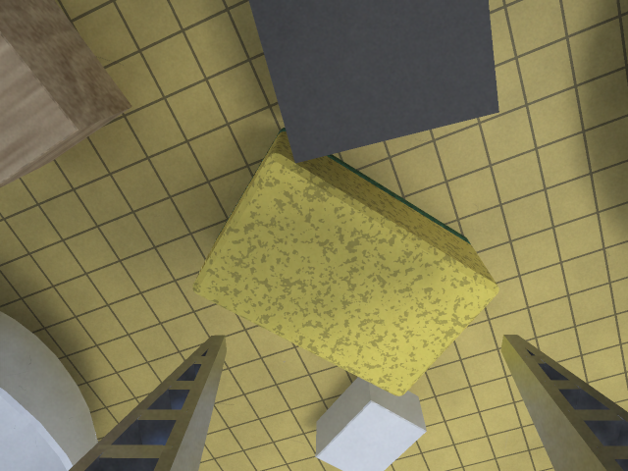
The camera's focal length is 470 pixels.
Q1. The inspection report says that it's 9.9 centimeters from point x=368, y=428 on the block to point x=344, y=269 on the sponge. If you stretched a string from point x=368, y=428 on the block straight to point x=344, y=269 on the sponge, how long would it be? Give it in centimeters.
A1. 9.9

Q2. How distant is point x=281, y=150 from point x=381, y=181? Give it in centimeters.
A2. 5.7

